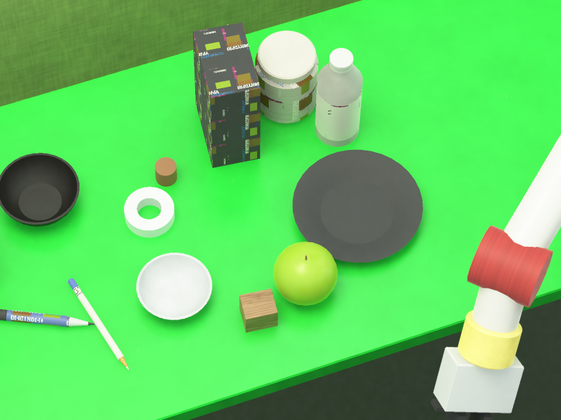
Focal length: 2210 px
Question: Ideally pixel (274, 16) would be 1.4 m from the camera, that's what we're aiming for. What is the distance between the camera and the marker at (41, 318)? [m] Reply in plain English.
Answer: Roughly 2.78 m from the viewpoint.

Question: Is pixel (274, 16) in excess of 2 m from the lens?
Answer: yes

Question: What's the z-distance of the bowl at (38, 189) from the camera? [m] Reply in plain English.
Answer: Roughly 2.88 m from the viewpoint.

